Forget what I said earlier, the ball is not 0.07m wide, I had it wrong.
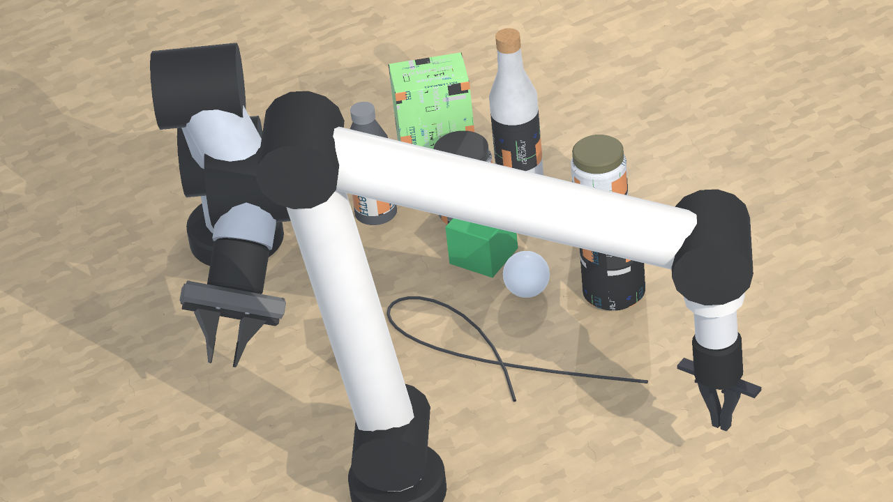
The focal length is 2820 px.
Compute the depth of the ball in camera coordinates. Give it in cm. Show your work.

Physical span ≈ 5.5 cm
Edge pixels: (503, 274), (549, 274)
Span in pixels = 549 - 503 = 46 px
Distance = focal length · physical span / span in pixels = 2820 · 5.5 / 46 = 337.2 cm
